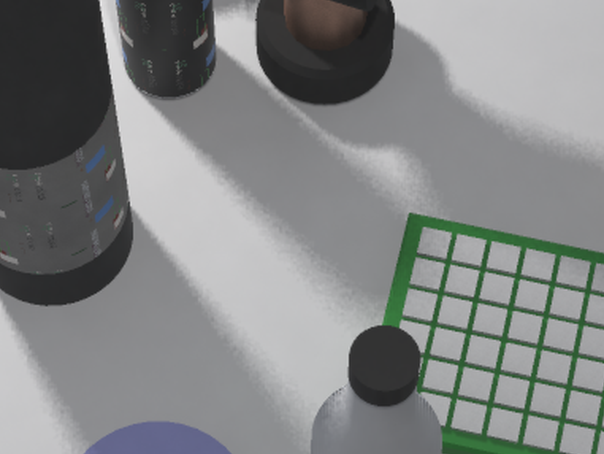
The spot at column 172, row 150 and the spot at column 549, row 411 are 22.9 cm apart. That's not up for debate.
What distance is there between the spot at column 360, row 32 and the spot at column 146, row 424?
about 22.1 cm
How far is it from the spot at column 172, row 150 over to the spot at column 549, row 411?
22.9 cm
